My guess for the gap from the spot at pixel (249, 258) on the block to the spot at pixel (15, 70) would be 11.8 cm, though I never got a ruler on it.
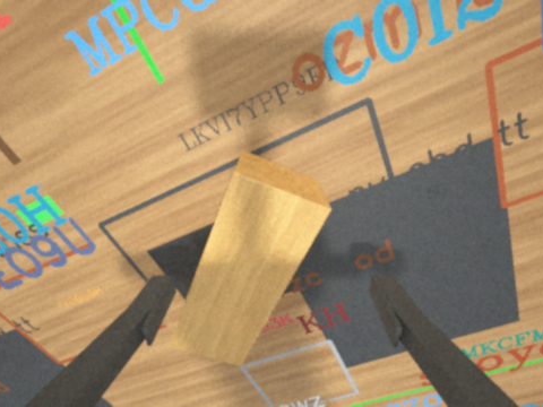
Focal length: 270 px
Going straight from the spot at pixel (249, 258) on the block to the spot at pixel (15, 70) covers 13.5 cm.
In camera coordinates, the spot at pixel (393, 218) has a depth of 15.2 cm.
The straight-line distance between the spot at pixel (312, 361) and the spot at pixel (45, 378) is 21.3 cm.
